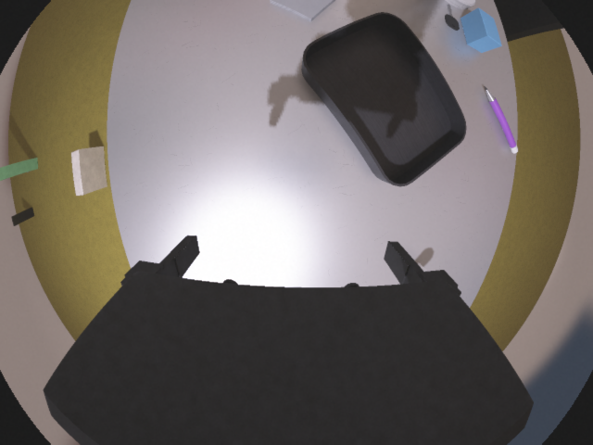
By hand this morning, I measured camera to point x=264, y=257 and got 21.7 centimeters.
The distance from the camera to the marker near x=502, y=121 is 15 centimeters.
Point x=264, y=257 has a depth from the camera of 21.7 centimeters.
